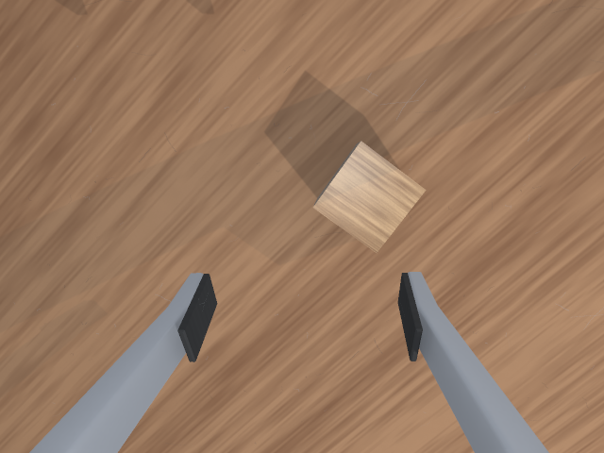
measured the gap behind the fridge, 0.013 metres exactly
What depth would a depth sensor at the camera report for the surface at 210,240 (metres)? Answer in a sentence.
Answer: Measured from the camera, the surface at 210,240 is 0.27 metres away.
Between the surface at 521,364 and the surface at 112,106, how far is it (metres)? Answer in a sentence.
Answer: As the crow flies, the surface at 112,106 to the surface at 521,364 is 0.37 metres.
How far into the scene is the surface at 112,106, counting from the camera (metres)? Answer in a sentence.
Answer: The scene depth at the surface at 112,106 is 0.26 metres.
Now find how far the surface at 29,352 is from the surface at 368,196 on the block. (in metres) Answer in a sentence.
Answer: The straight-line distance between the surface at 368,196 on the block and the surface at 29,352 is 0.3 metres.
